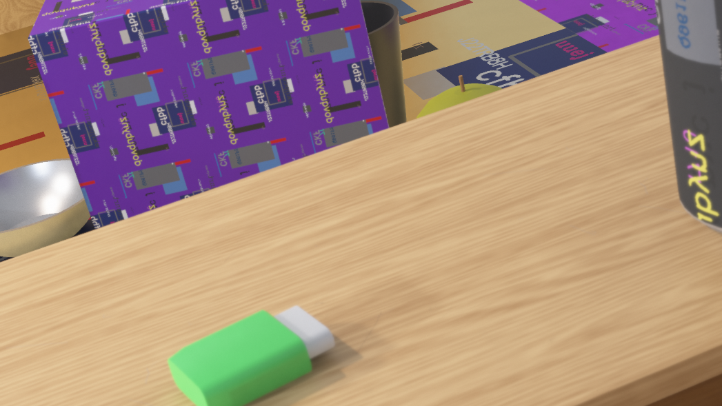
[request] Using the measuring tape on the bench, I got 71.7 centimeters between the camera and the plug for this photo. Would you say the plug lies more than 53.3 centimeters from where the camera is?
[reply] yes
